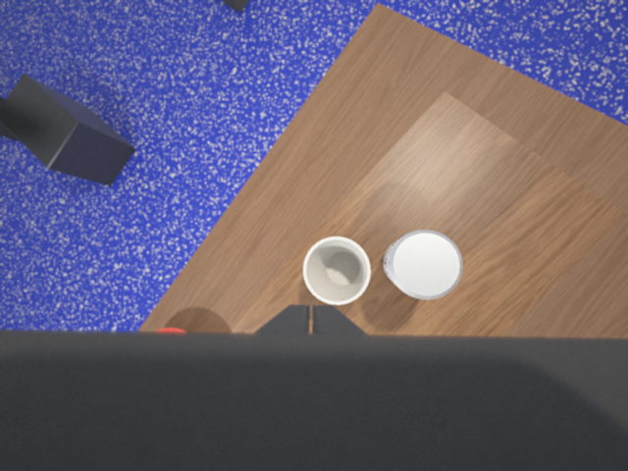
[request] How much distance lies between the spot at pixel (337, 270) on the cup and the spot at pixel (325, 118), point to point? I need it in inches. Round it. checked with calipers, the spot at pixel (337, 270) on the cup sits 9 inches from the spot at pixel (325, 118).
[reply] 9 inches
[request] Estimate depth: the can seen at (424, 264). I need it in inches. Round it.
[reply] about 9 inches
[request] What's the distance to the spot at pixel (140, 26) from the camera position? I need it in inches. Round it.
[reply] about 53 inches
